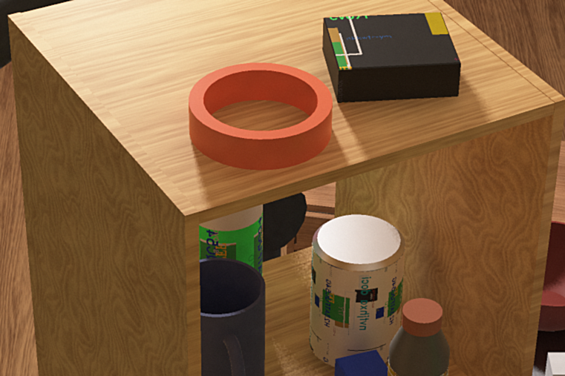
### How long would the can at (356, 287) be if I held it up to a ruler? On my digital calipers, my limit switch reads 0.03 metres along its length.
Around 0.11 metres, longest side.

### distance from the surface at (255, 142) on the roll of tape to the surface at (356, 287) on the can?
Straight line: 0.29 metres.

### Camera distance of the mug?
Depth: 1.39 metres.

